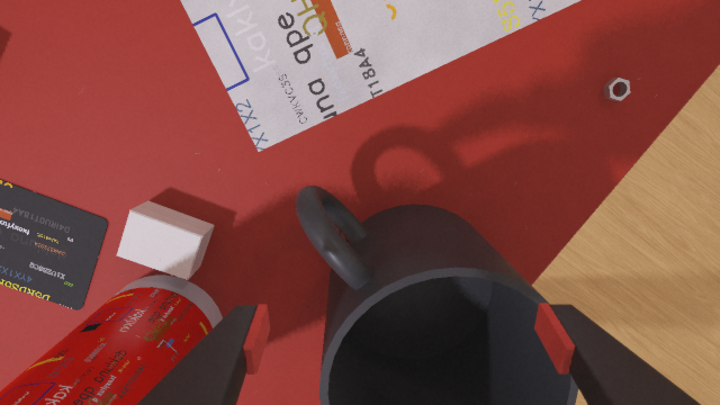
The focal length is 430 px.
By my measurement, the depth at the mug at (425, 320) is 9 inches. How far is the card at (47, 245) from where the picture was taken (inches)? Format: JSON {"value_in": 8.5}
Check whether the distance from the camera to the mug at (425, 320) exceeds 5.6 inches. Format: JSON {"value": true}
